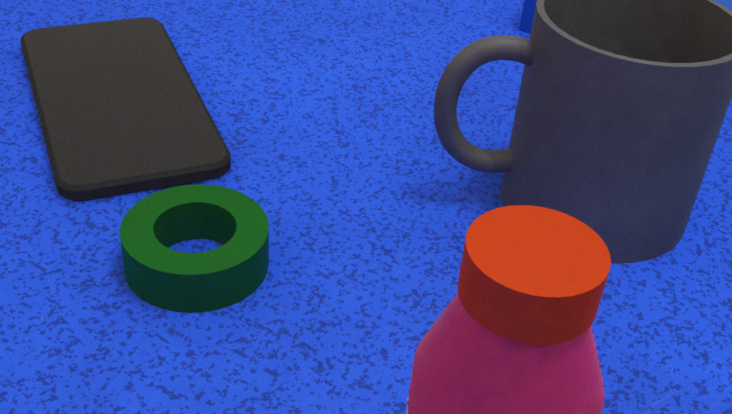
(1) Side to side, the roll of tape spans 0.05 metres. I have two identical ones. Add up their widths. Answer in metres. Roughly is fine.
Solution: 0.1 metres.
